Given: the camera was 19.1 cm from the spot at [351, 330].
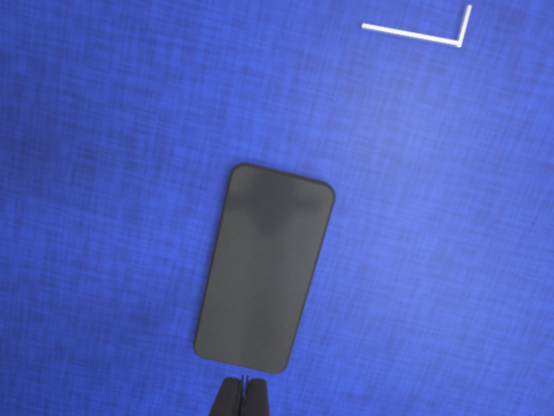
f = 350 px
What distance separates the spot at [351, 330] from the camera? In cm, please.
19.1 cm

